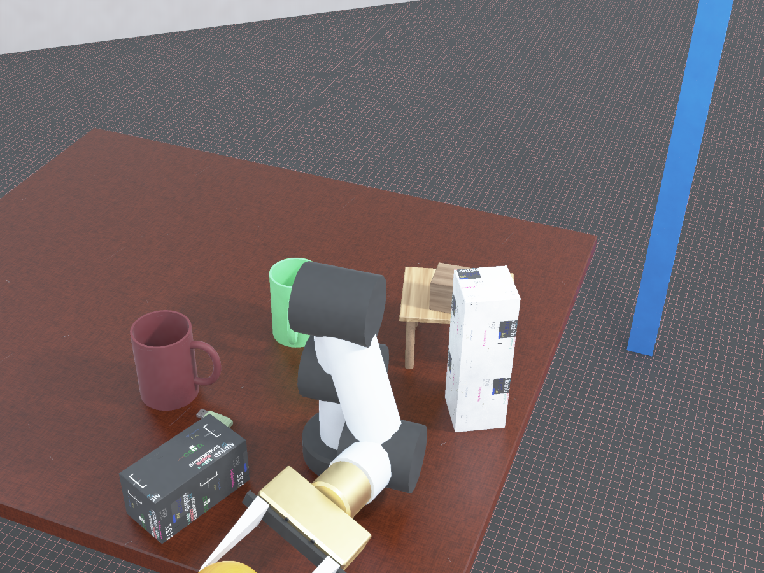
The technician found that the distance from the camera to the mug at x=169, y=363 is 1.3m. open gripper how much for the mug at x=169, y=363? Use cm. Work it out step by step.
Distance from the camera ≈ 130.0 cm (given)
Edge pixels: (136, 365), (216, 351)
Size in the image = √((216 − 136)² + (365 − 351)²) = 81 px
Focal length ≈ 1020 px
Real size = distance from the camera × size in the image ÷ focal length = 130.0 × 81 ÷ 1020 = 10.3 cm
